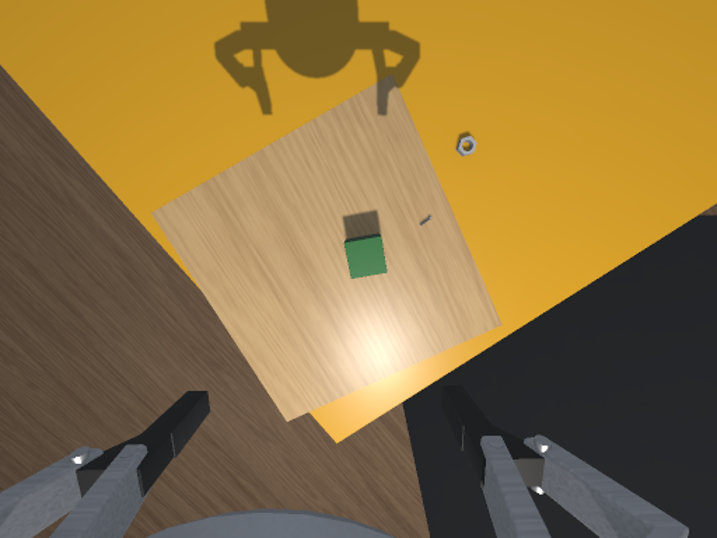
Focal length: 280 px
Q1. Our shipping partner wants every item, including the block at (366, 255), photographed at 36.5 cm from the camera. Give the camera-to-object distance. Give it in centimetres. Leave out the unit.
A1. 32.7

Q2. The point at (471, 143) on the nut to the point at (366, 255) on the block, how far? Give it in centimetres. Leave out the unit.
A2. 18.6

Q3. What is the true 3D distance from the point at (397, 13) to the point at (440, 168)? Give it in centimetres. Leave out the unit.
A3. 17.7

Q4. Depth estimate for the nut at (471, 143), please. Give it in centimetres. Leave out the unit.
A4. 33.6

